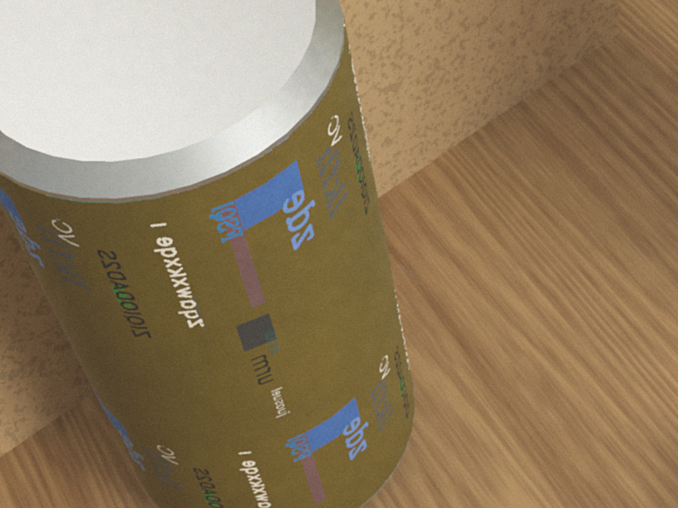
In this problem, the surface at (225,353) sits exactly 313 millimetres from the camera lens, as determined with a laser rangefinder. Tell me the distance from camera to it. 313 millimetres
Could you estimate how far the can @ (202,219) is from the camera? 279 millimetres
